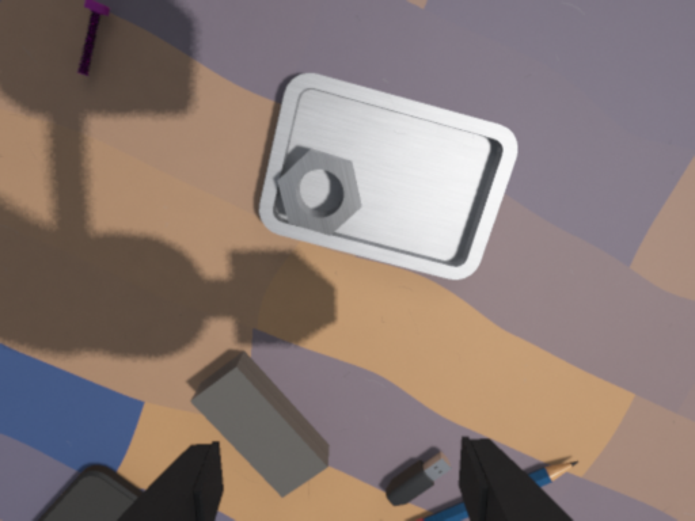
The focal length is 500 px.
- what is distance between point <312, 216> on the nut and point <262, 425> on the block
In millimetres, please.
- Approx. 105mm.
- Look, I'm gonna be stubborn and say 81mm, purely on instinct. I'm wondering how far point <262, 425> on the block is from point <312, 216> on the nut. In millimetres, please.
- Approx. 105mm.
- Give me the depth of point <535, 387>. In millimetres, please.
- Approx. 257mm.
